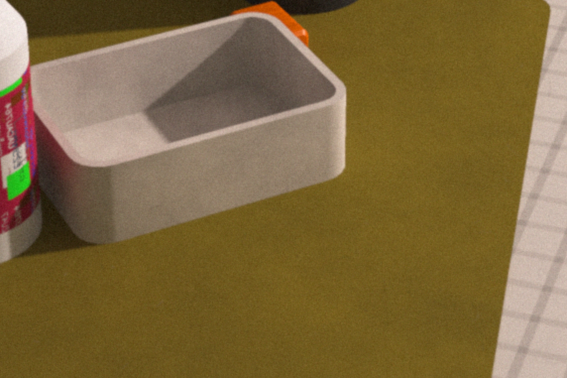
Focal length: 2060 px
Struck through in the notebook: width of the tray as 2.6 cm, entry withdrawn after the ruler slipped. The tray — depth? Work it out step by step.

Actual span ≈ 14.3 cm
Edges: (37, 163), (344, 85)
Span in pixels = √((344 - 37)² + (163 - 85)²) = 317 px
Distance from the camera = focal length · actual span / span in pixels = 2060 · 14.3 / 317 = 92.9 cm
